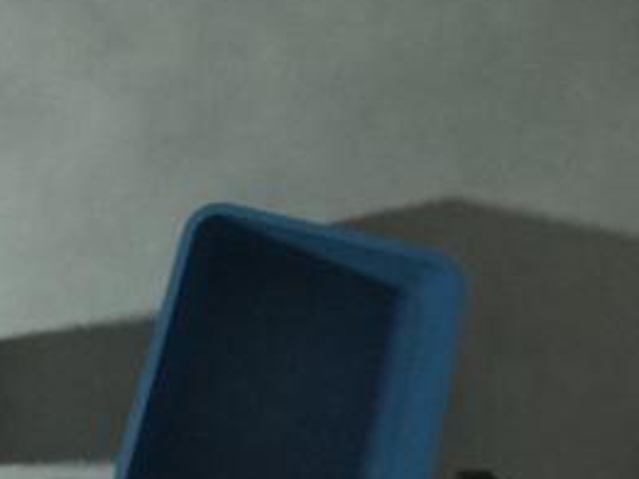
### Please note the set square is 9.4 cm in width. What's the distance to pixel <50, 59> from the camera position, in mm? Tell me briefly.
Roughly 363 millimetres from the viewpoint.

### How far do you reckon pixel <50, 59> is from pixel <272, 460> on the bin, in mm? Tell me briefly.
Just about 225 millimetres.

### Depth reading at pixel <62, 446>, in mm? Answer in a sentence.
Pixel <62, 446> sits about 323 millimetres away.

